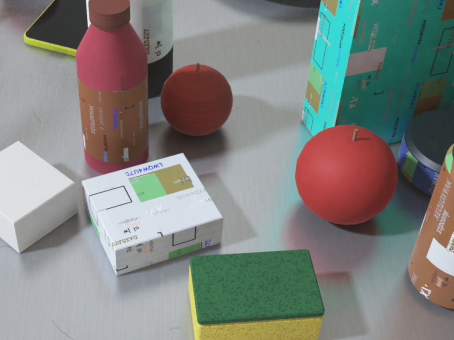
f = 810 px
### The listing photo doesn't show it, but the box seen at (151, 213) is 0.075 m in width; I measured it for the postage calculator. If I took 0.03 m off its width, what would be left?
0.045 m

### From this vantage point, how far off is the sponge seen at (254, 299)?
About 0.452 m

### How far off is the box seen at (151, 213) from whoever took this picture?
About 0.503 m

